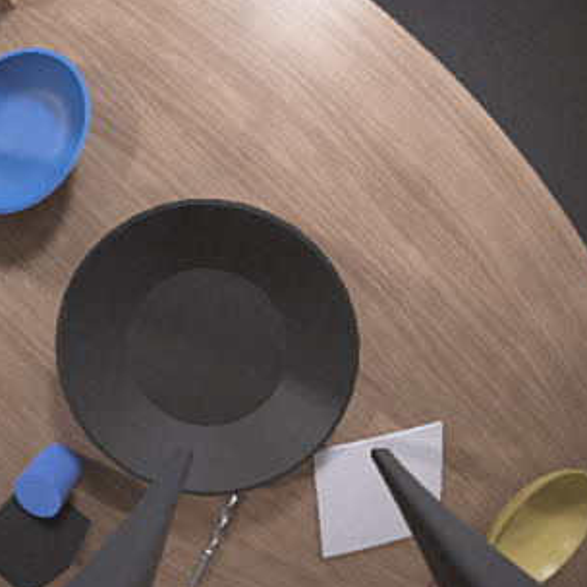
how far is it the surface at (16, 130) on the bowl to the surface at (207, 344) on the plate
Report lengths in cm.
approximately 16.9 cm

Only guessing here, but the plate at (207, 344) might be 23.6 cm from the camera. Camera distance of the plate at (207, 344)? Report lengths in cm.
approximately 22.2 cm

